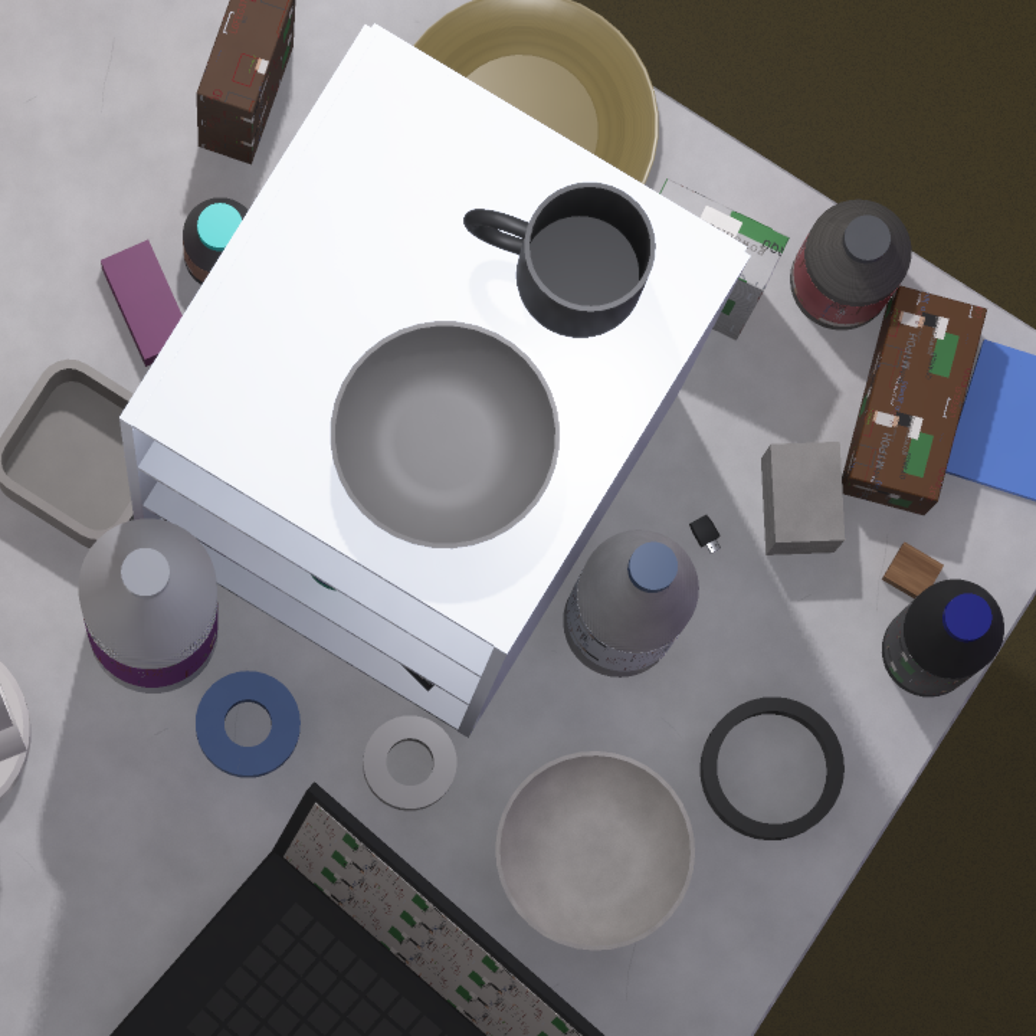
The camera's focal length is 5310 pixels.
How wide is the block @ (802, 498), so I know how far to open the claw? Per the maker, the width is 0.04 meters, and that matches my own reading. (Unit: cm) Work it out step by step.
Actual size ≈ 4.0 cm (your figure)
Answer: 4.0 cm
